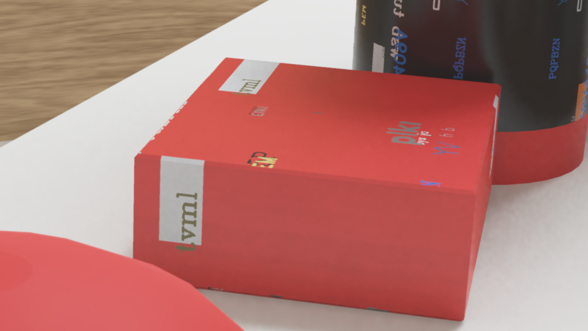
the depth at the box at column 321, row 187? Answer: 12.6in
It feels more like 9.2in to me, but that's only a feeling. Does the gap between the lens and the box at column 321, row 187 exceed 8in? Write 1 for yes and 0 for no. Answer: 1
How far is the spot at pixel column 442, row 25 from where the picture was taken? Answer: 15.6in
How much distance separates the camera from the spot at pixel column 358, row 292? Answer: 12.9in
